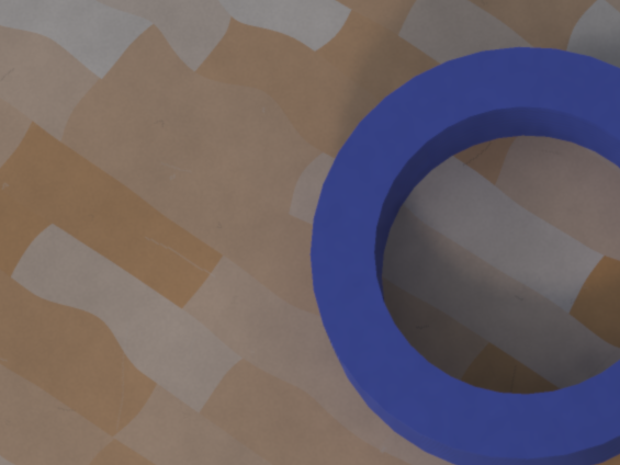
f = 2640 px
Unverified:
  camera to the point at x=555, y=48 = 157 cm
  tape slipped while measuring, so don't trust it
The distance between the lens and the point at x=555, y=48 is 68 cm.
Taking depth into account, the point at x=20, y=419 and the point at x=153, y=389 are 4 cm apart.
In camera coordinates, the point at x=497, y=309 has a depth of 69 cm.
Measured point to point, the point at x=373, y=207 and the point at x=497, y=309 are 4 cm apart.
